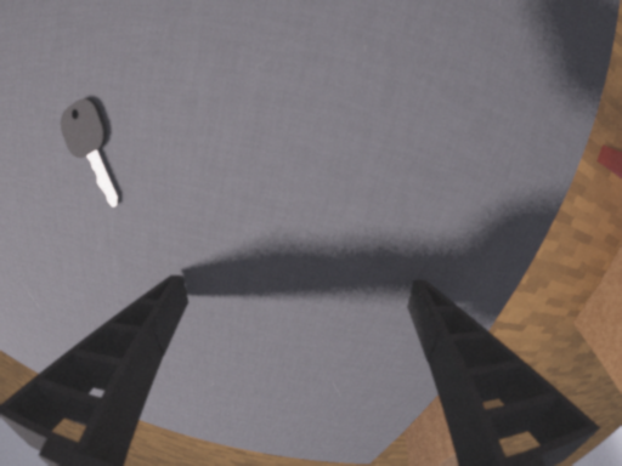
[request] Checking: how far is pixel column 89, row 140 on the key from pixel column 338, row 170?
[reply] 0.092 meters
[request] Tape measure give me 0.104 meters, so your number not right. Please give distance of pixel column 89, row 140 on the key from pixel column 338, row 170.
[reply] 0.104 meters
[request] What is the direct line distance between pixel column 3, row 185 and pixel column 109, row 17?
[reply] 0.118 meters
